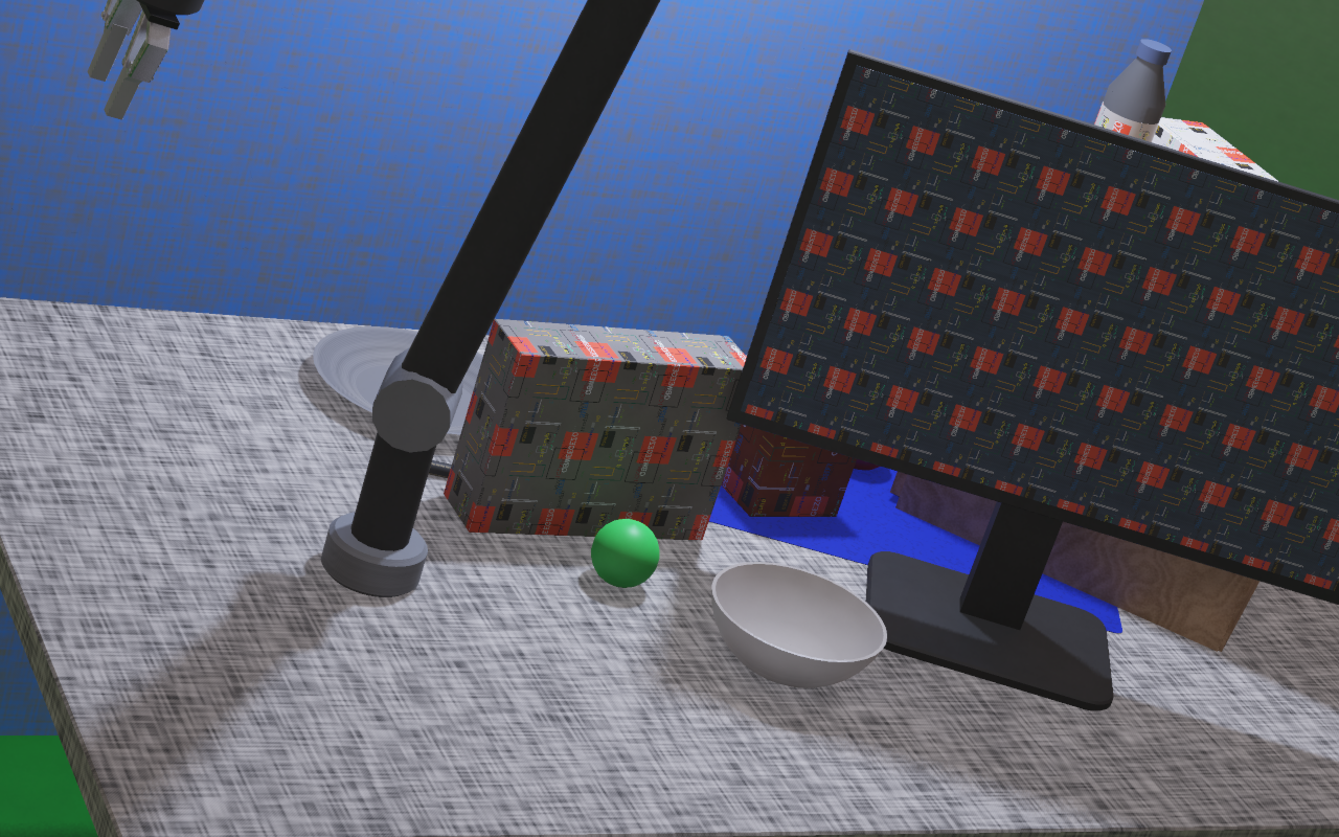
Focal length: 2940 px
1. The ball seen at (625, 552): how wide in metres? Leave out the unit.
0.06
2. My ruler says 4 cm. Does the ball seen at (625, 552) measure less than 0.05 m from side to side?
yep
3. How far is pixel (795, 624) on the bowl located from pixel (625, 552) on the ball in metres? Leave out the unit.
0.11
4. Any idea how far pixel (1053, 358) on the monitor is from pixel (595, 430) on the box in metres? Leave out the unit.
0.28
